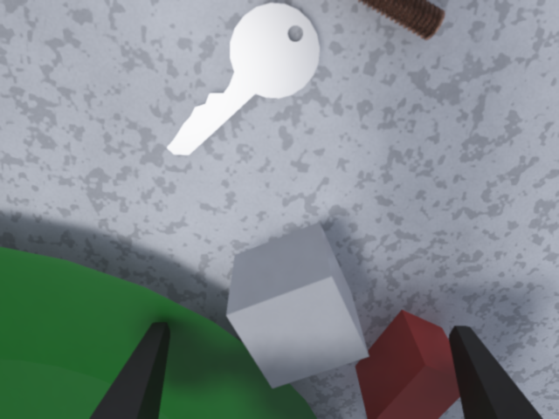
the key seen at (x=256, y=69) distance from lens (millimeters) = 112
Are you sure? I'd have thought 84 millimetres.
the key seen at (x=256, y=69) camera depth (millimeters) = 112
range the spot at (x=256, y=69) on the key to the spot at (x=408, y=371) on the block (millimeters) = 102
